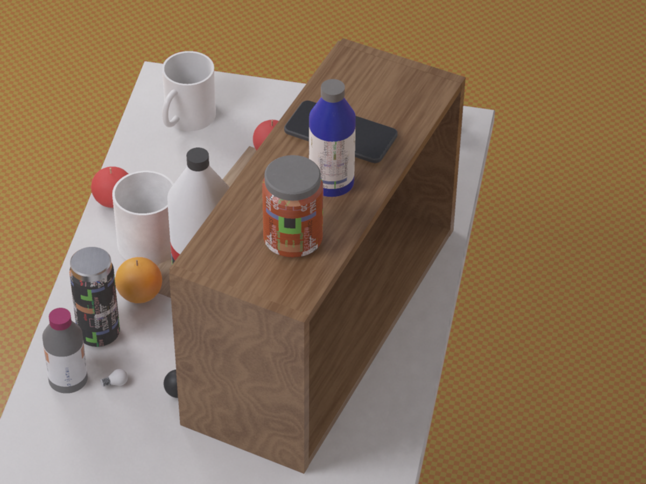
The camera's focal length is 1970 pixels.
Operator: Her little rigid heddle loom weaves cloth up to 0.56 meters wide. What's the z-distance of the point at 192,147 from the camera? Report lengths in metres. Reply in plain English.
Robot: Somewhere near 3.08 meters.
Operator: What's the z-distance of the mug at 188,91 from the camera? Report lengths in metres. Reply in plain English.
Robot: Looks like 3.04 meters.
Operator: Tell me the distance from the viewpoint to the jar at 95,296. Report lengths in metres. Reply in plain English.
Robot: Looks like 2.71 meters.
